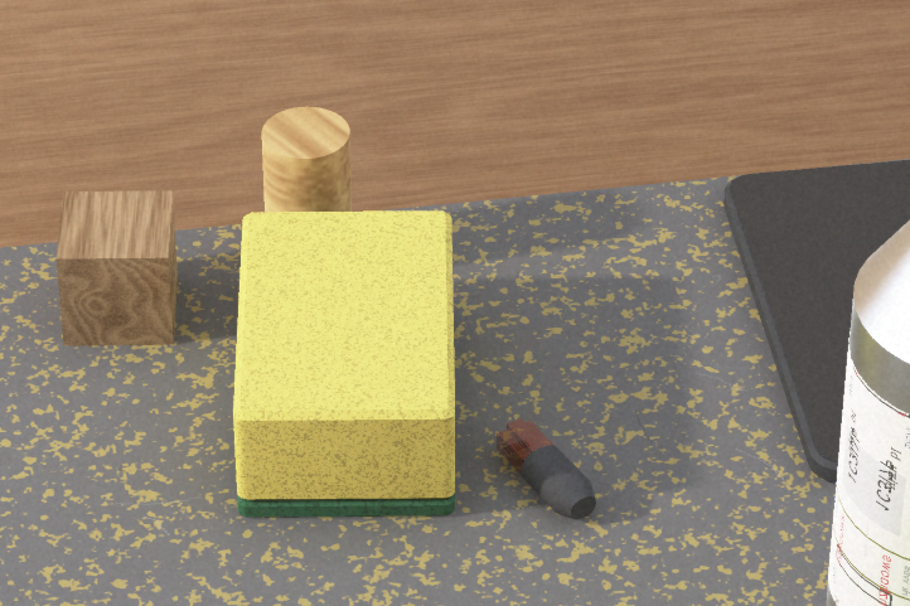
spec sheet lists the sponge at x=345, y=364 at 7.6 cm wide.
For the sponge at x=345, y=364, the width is 7.6 cm.
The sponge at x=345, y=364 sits 133 cm from the camera.
